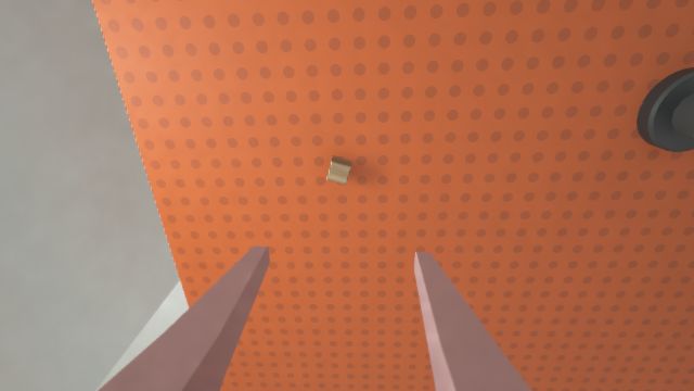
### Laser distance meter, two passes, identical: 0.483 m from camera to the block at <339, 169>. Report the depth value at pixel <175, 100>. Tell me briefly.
0.481 m.

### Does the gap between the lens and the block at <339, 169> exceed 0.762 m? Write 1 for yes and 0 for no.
0

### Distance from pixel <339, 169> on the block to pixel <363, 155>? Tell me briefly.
I get 0.047 m.

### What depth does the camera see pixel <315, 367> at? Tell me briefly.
0.711 m.

